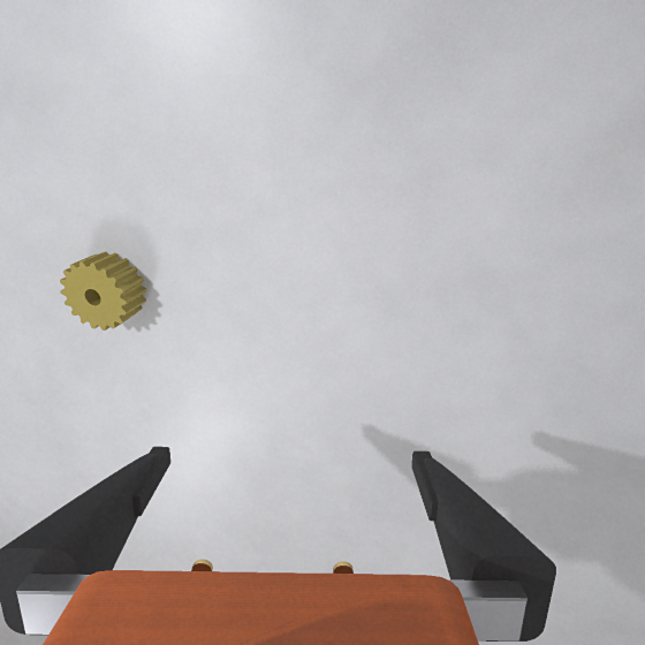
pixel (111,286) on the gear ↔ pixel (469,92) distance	21.8 centimetres
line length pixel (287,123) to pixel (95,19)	11 centimetres
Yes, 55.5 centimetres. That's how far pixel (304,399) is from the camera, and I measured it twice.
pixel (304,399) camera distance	55.5 centimetres
